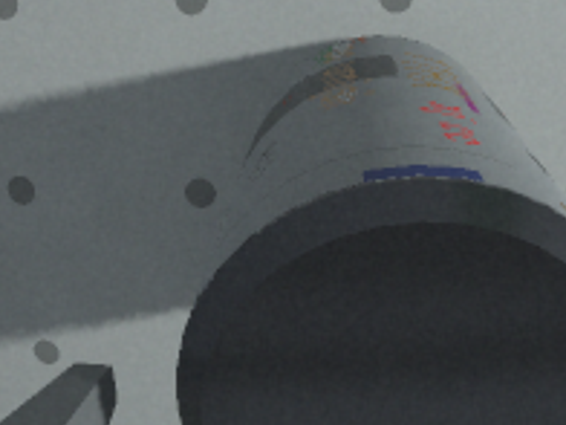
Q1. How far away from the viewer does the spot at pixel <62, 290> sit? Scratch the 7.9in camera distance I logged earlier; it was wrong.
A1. 9.5in.

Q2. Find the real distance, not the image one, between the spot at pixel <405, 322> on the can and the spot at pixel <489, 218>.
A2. 0.7in.

